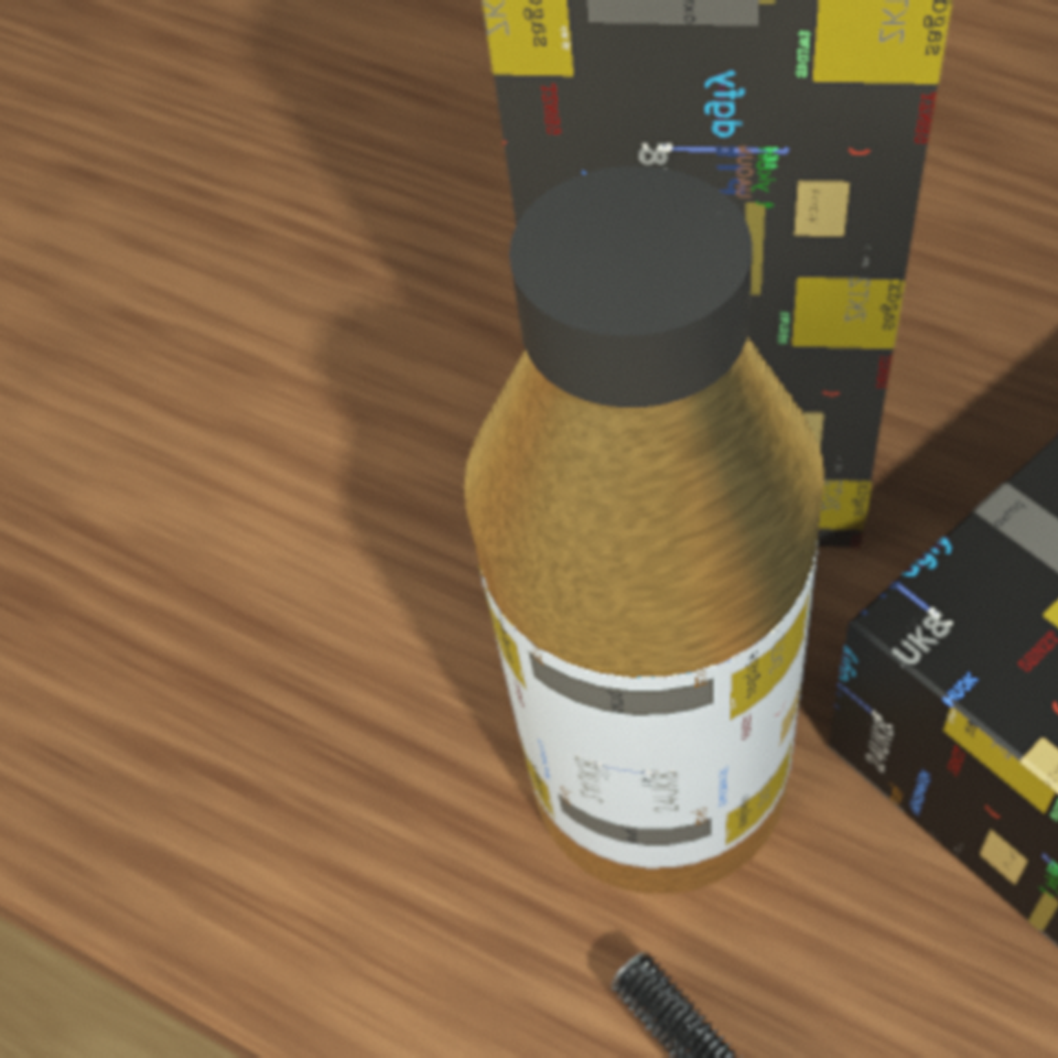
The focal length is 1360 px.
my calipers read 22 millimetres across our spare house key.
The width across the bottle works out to 51 millimetres.
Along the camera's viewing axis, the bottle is 182 millimetres out.
